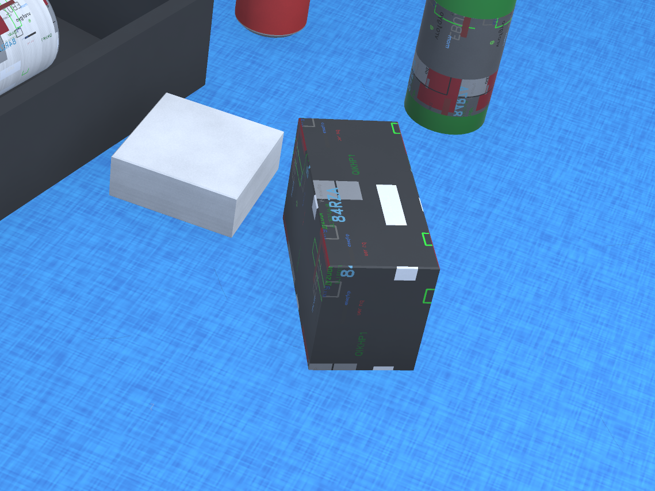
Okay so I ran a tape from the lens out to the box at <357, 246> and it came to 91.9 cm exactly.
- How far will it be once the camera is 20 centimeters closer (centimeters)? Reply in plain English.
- That would be 71.9 centimeters.
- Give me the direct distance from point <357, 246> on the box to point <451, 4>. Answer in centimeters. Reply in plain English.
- Between point <357, 246> on the box and point <451, 4>, the distance is 29.3 centimeters.
